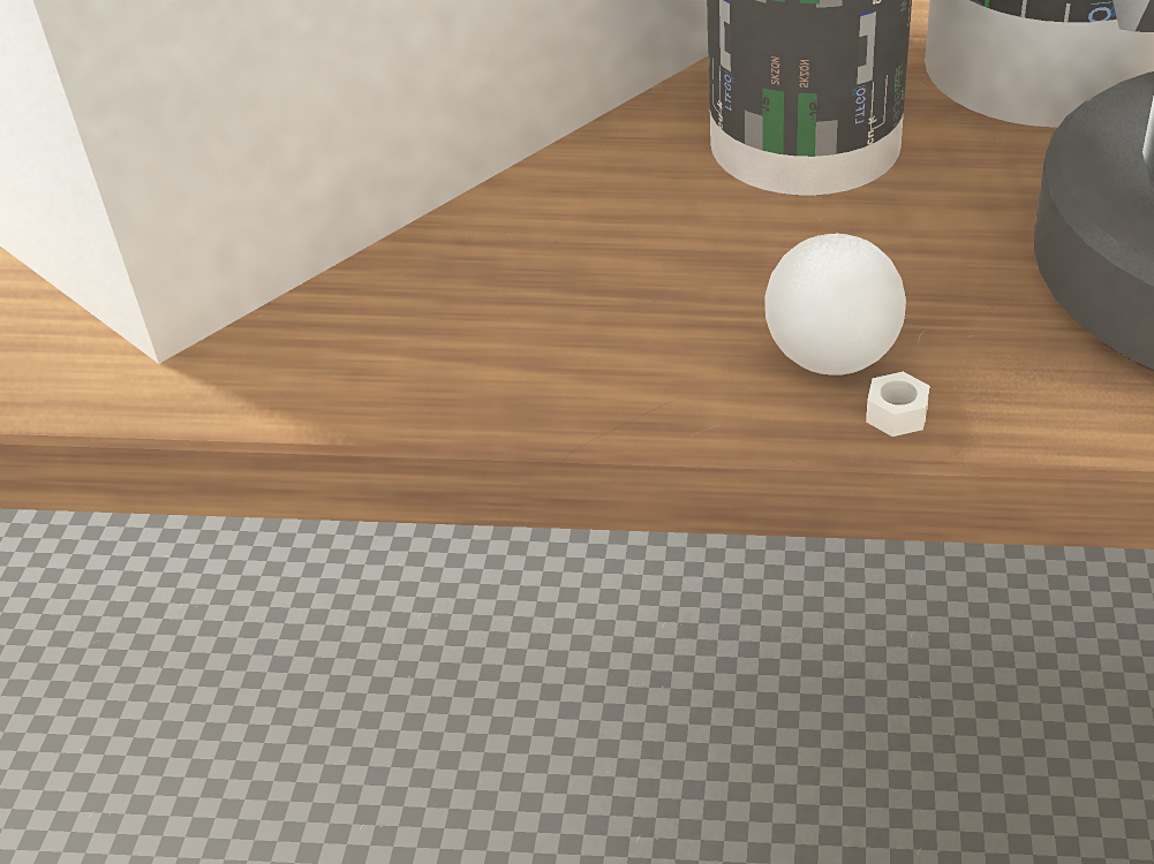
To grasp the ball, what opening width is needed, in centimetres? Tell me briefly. Around 3.8 cm, I'd say.
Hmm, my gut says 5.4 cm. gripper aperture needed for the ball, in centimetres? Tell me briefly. About 3.8 cm across.
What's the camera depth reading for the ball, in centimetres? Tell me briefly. About 41.7 cm from the camera.
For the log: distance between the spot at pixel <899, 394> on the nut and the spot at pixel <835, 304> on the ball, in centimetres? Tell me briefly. Around 3.5 cm, point to point.
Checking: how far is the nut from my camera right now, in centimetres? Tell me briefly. The camera is 43.3 cm from the nut.
